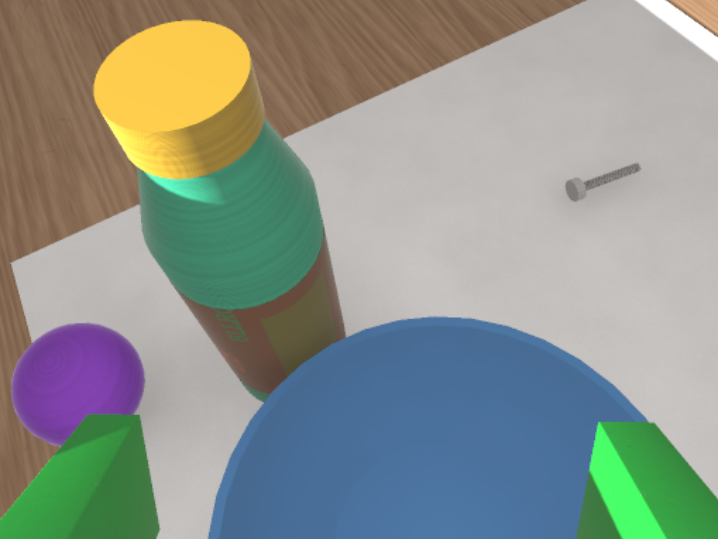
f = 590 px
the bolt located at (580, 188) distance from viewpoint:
24.8 cm
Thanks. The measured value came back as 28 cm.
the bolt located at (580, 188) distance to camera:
28 cm
